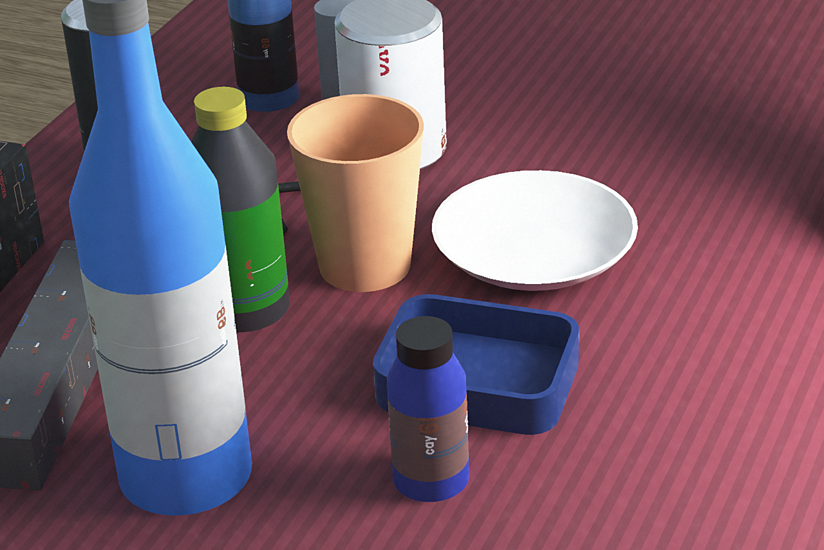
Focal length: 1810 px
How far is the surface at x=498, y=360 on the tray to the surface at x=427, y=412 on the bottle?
Around 14.2 cm, point to point.
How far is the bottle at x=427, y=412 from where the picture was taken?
That's 96.1 cm.
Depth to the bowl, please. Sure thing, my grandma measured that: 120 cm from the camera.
120 cm.
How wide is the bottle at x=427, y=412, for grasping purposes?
4.2 cm wide.
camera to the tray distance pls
The camera is 108.7 cm from the tray.
